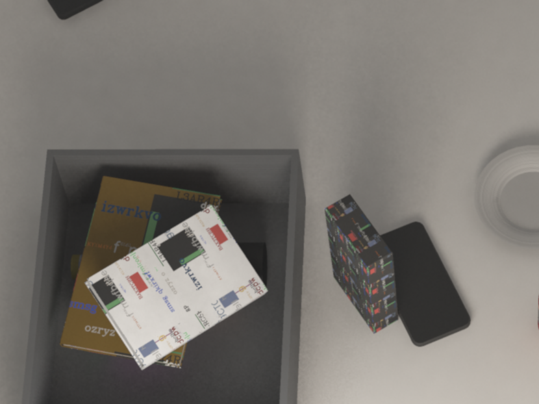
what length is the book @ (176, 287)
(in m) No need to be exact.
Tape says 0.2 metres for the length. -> 0.2 metres
